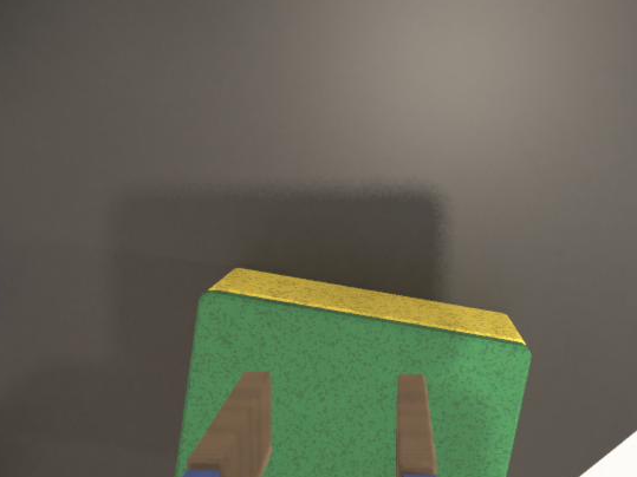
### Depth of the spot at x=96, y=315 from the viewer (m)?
The spot at x=96, y=315 sits about 0.243m away.

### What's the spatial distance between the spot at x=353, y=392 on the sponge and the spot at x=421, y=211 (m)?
Close to 0.064m.

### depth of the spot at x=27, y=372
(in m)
It's 0.248m away.

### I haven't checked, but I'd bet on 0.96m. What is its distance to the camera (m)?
The camera is 0.248m from the spot at x=27, y=372.

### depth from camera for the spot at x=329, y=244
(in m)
Close to 0.231m.

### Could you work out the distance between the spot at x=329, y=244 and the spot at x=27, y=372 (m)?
It's about 0.112m.

